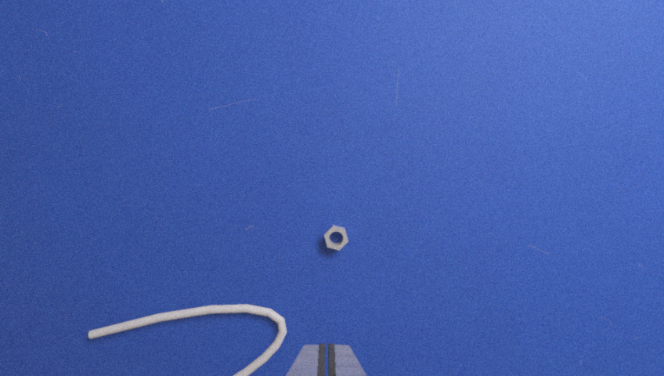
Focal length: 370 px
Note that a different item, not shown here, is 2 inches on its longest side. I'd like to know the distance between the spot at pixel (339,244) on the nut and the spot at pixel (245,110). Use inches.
4.8

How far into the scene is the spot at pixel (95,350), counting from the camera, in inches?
11.2

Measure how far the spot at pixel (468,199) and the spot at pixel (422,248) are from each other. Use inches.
2

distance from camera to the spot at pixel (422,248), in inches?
11

